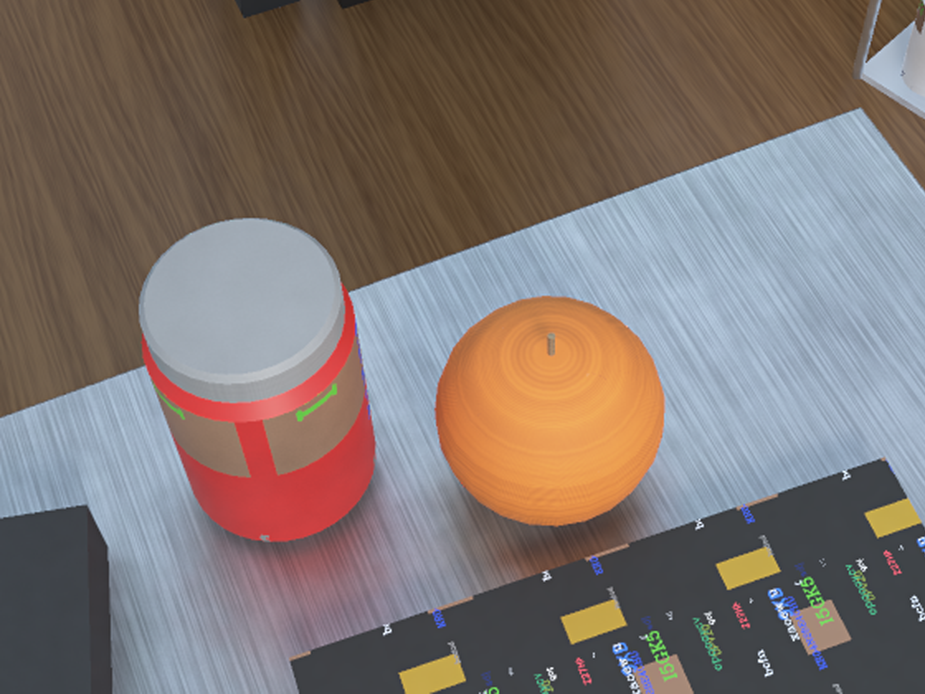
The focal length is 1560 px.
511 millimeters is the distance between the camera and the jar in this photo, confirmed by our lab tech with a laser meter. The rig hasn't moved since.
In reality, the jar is 70 millimeters wide.
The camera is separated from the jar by 511 millimeters.
